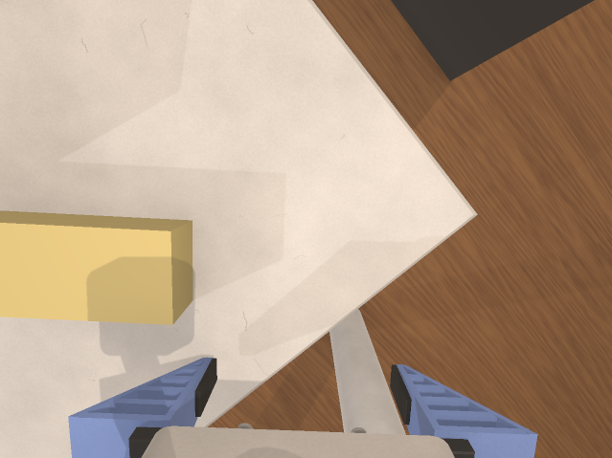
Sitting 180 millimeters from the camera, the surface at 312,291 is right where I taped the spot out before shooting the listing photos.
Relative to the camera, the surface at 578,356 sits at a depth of 1052 millimeters.
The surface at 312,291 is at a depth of 180 millimeters.
